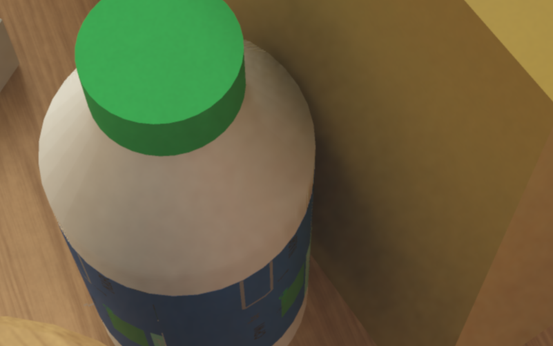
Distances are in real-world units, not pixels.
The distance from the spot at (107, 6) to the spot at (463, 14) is 7.5 centimeters.
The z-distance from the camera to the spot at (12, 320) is 18.2 centimeters.
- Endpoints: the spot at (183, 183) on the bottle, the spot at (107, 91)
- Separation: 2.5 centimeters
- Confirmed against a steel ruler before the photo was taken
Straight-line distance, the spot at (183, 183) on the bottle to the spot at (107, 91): 2.5 centimeters.
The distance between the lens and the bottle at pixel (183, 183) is 22.2 centimeters.
